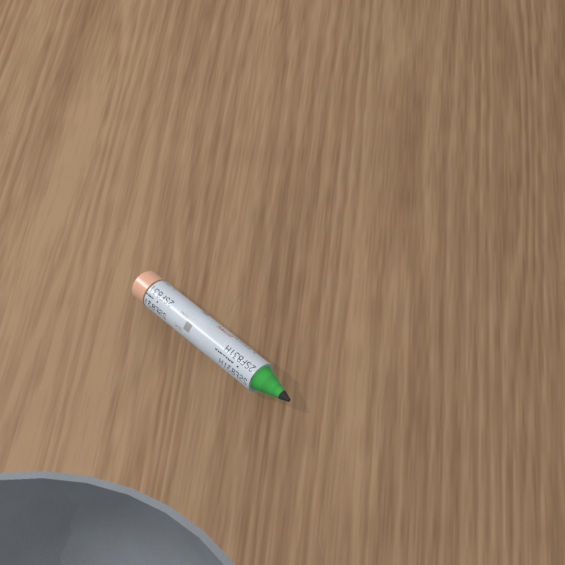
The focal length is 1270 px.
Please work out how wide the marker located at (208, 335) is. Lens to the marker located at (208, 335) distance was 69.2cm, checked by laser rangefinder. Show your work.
Depth = 69.2 cm (your figure)
Edge pixels: (203, 352), (223, 326)
Span in pixels = √((223 − 203)² + (352 − 326)²) = 33 px
Real span = depth × span in pixels ÷ focal length = 69.2 × 33 ÷ 1270 = 1.8 cm
